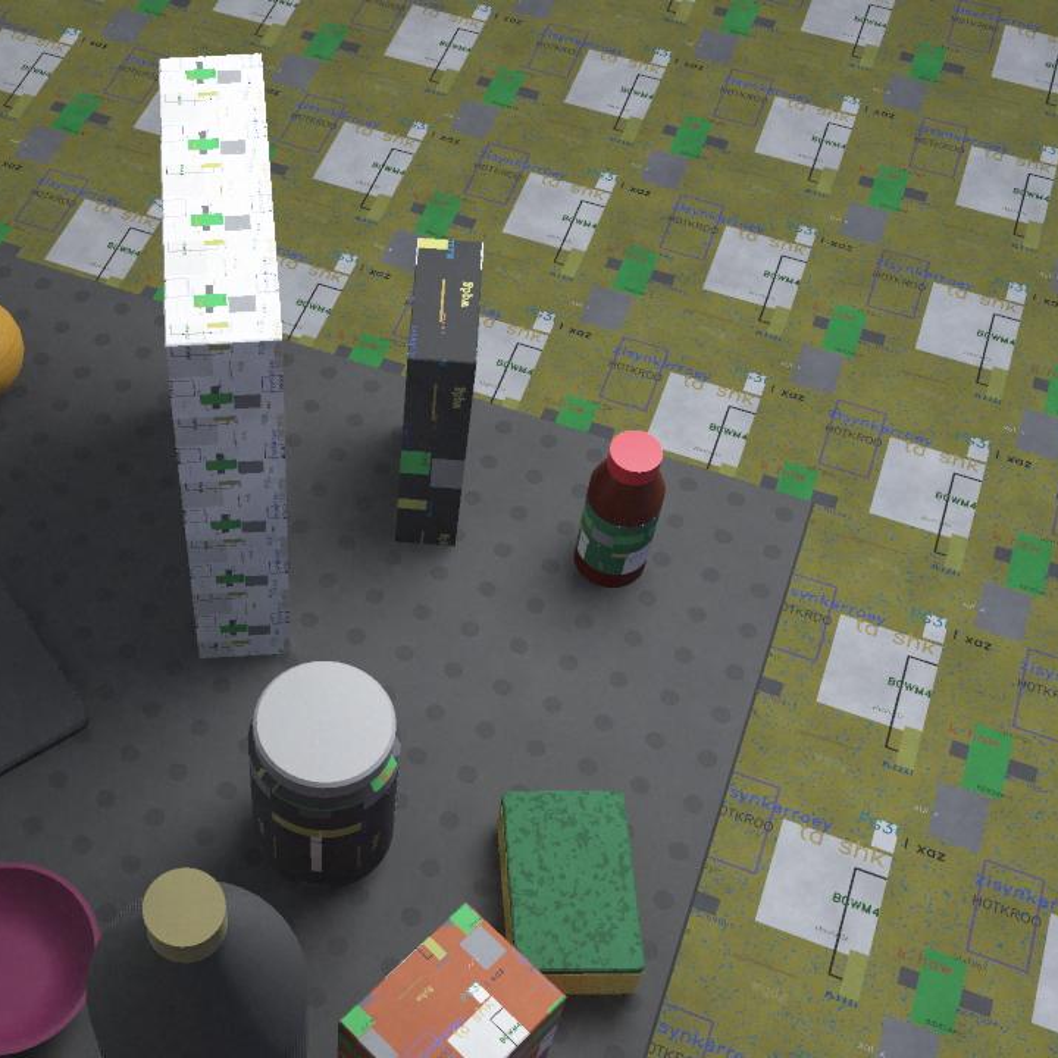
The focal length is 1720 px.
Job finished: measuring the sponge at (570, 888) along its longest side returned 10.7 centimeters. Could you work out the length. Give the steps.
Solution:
True span = 10.7 cm, as given
No estimate is needed, so the answer is 10.7 cm.
